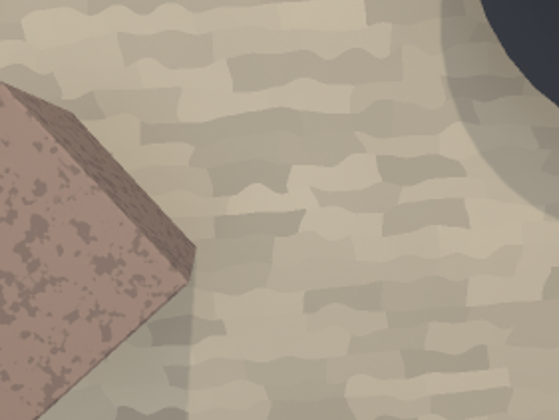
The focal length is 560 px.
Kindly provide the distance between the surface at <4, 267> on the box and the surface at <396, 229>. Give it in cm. 13.8 centimetres
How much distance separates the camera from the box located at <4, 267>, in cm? 12.8 centimetres
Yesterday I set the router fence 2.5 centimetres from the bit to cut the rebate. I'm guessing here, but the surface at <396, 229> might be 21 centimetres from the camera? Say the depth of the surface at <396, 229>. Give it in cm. 21.1 centimetres
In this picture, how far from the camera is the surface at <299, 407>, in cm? 21.1 centimetres
